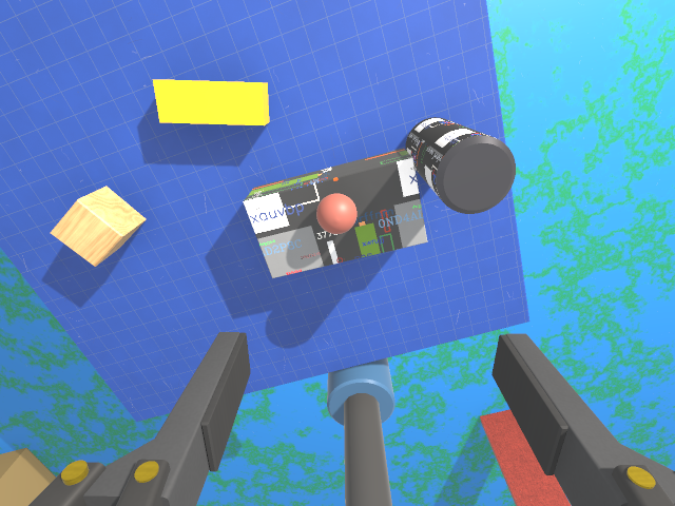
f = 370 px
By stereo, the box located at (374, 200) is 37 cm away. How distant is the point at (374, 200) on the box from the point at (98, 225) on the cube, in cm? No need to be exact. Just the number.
28

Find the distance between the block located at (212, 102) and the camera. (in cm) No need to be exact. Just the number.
36

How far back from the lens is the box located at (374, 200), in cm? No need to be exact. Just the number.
37

